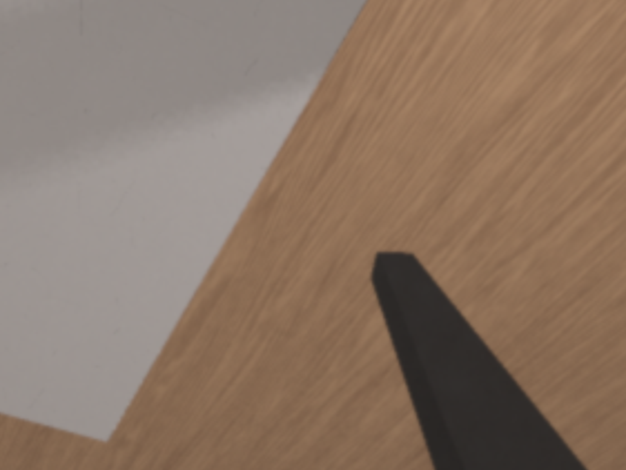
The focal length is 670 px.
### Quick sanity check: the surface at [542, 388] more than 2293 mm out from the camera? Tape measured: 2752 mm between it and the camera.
Yes

